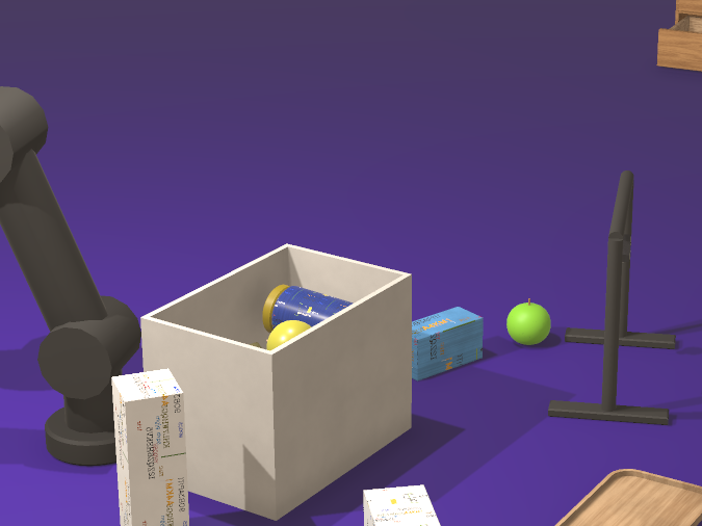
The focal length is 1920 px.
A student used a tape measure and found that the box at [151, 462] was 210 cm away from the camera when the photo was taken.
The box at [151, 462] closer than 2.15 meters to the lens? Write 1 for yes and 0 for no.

1

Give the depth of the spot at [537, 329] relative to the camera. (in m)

That's 2.63 meters.

